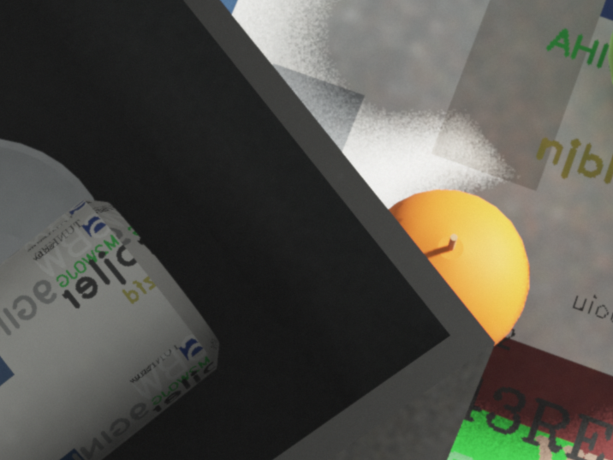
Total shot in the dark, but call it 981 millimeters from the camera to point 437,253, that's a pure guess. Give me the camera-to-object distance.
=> 764 millimeters.
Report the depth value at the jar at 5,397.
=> 683 millimeters.
